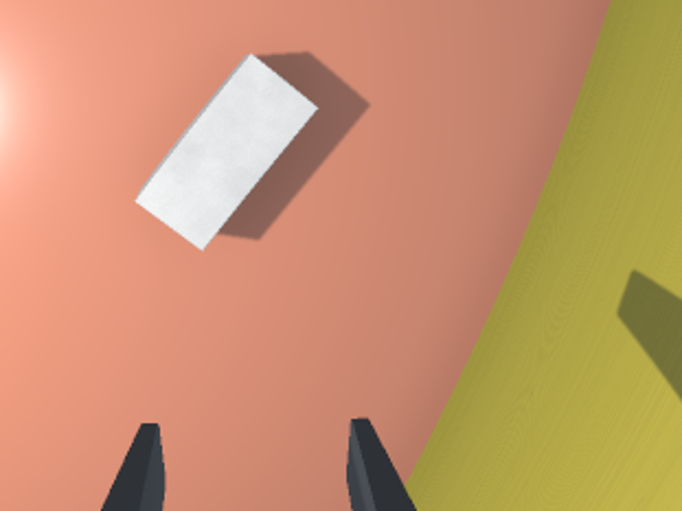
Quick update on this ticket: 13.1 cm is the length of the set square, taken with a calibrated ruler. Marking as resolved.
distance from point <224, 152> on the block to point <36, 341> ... 19.3 cm.
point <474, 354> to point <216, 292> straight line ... 19.8 cm.
